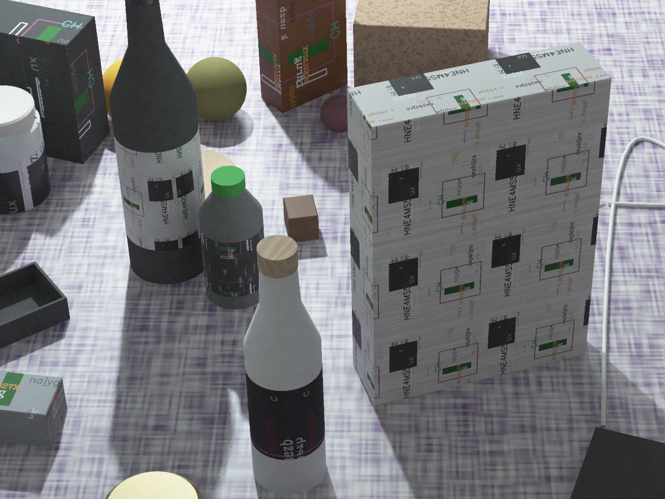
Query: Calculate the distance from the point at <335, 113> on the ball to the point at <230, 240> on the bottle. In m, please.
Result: About 0.29 m.
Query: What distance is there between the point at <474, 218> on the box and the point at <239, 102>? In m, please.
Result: About 0.48 m.
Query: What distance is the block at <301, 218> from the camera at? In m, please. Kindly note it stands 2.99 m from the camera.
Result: 2.99 m.
